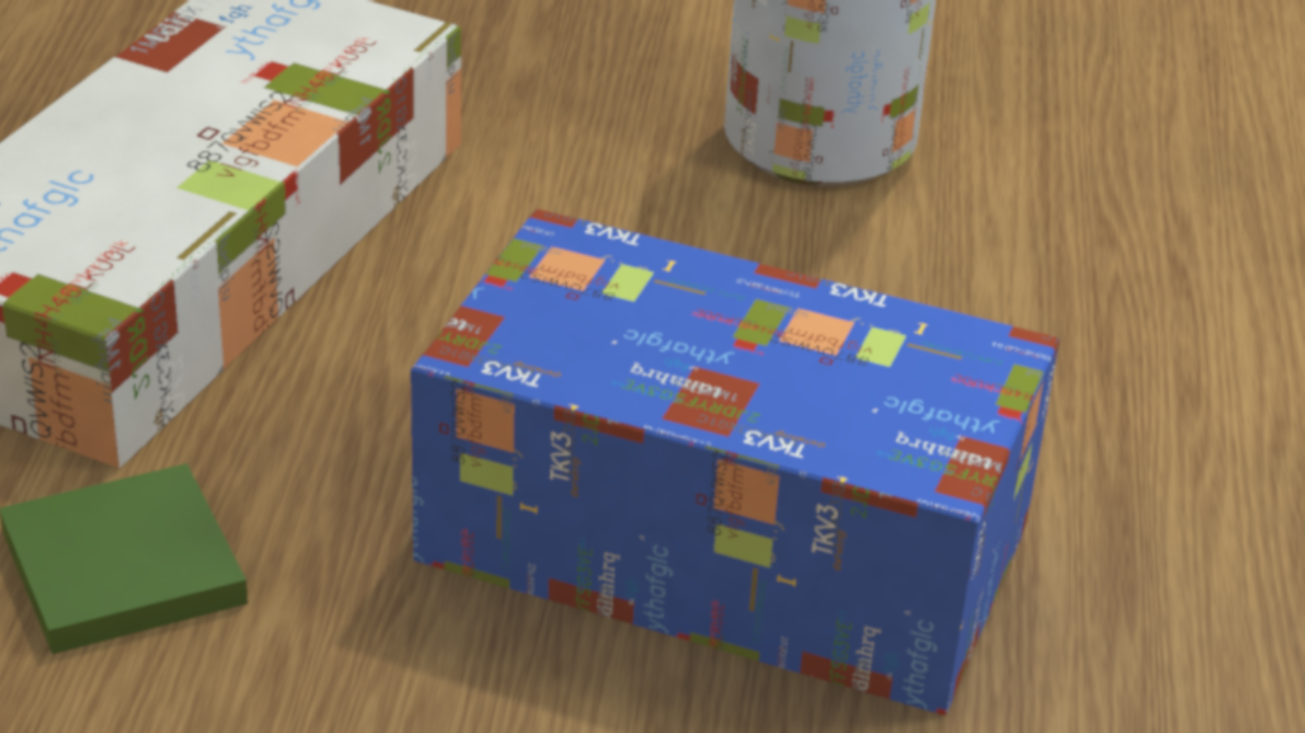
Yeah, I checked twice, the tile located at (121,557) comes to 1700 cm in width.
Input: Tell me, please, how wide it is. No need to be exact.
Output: 1700 cm can't be right. It looks like about 6 cm.
